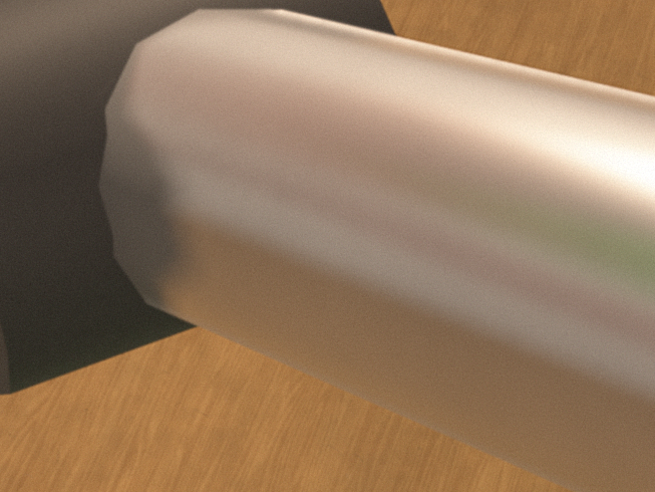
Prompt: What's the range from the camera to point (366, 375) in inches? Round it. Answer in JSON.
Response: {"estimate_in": 14}

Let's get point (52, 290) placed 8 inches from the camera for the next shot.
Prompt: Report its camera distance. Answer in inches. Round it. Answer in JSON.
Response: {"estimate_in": 15}

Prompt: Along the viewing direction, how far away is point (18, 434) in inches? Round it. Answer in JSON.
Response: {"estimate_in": 73}

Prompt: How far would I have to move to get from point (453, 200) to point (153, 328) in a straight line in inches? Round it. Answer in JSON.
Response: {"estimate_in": 4}

